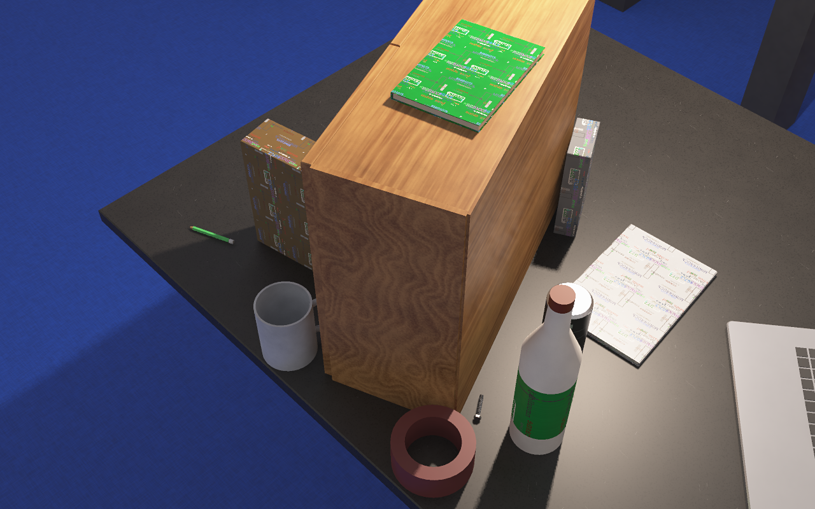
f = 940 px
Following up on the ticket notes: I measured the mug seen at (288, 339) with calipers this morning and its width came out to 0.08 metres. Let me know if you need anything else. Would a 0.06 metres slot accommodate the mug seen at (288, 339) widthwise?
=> no
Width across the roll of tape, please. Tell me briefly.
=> 0.11 metres wide.
